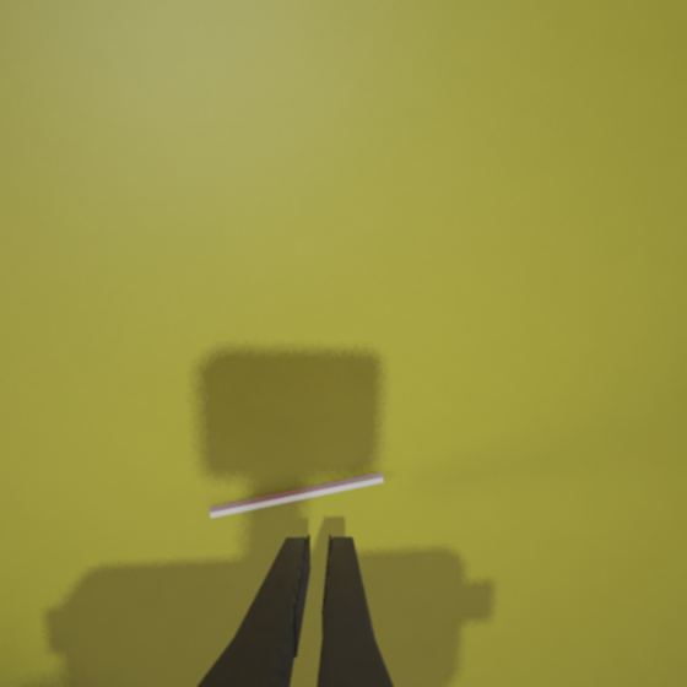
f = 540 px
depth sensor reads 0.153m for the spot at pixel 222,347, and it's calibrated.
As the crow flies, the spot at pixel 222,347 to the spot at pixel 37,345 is 0.048m.
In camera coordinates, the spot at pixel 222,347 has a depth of 0.153m.
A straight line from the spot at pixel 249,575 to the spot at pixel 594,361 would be 0.133m long.
